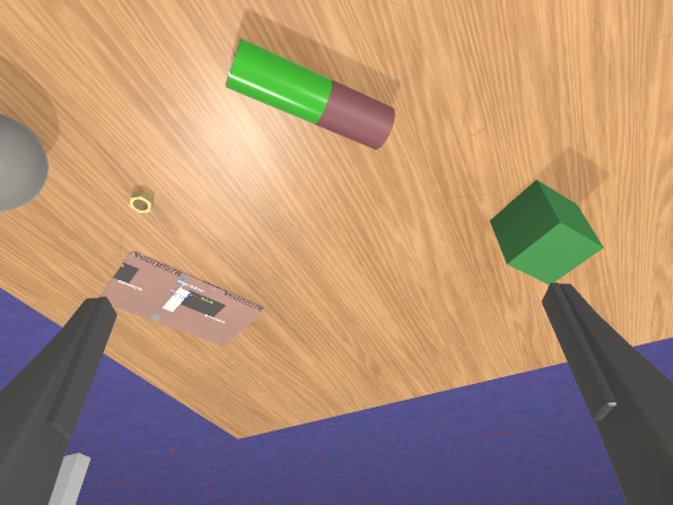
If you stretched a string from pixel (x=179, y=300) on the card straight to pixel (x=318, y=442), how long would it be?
The 3D distance between pixel (x=179, y=300) on the card and pixel (x=318, y=442) comes to 246.7 cm.
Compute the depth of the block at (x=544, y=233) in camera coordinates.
Measured from the camera, the block at (x=544, y=233) is 20.8 cm away.
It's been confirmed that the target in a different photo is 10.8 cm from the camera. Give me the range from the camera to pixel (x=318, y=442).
The distance between the lens and pixel (x=318, y=442) is 252.9 cm.
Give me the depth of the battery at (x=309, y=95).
The battery at (x=309, y=95) has a depth from the camera of 17.1 cm.
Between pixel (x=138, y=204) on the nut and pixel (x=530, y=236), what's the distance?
Going straight from pixel (x=138, y=204) on the nut to pixel (x=530, y=236) covers 18.9 cm.
